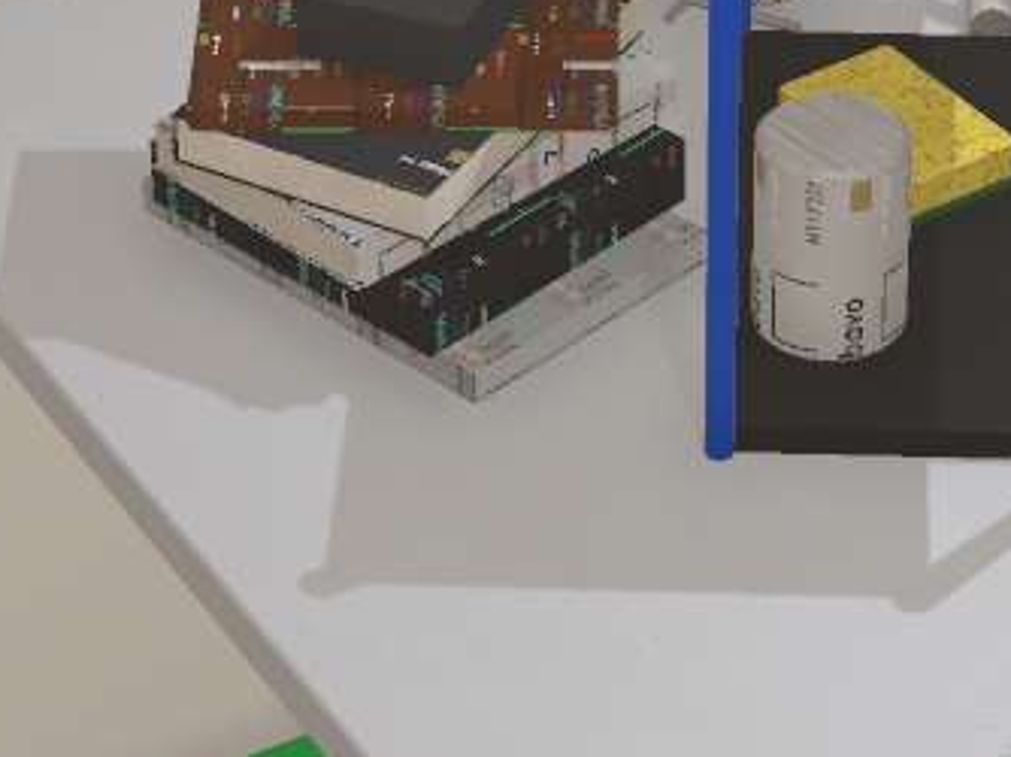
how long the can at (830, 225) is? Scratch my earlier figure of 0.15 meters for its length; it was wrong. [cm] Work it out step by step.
Depth ~ 243.6 cm
Endpoints: (828, 361), (833, 95)
Size in the image = sqrt((833 - 828)**2 + (361 - 95)**2) = 266 px
Focal length ~ 5150 px
Real size = depth * size in the image / focal length = 243.6 * 266 / 5150 = 12.6 cm
